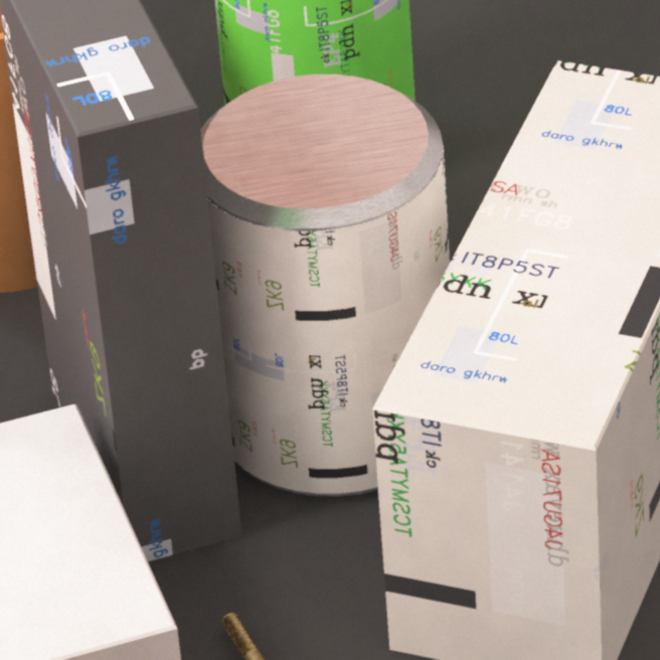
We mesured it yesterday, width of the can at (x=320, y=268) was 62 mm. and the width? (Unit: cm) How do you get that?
Real span = 6.2 cm (from the question)
Answer: 6.2 cm
